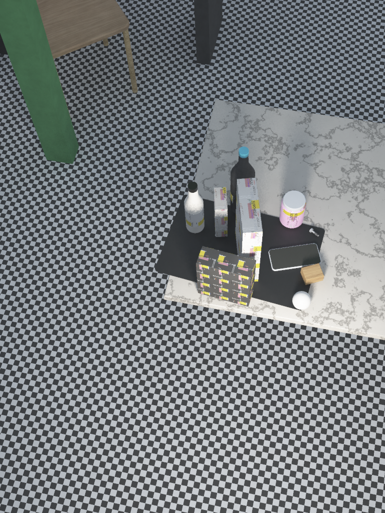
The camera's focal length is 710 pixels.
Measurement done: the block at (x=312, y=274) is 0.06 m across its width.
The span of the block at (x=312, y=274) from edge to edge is 0.06 m.
